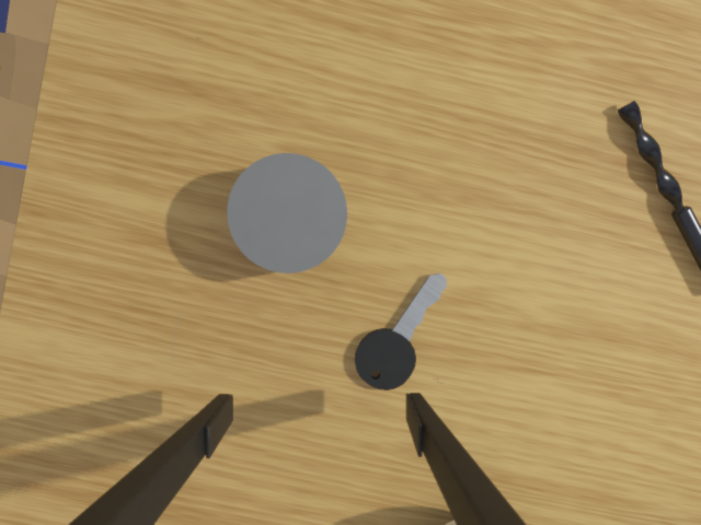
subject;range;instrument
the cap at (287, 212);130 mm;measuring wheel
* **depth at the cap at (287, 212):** 130 mm
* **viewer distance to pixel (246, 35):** 142 mm
